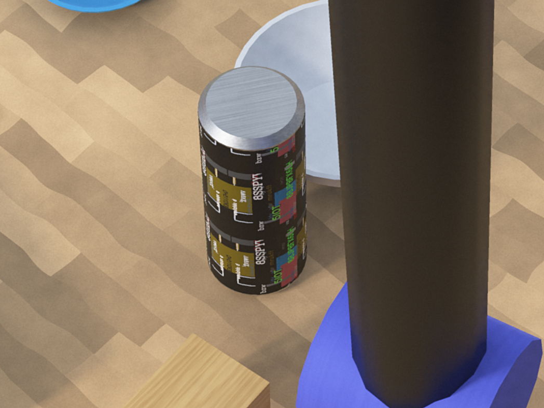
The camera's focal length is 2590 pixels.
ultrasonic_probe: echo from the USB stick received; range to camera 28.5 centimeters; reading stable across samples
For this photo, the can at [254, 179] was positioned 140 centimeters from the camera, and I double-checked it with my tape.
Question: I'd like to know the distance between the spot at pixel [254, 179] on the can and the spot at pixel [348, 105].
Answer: 37.8 centimeters

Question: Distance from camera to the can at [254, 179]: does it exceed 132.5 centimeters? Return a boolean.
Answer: true

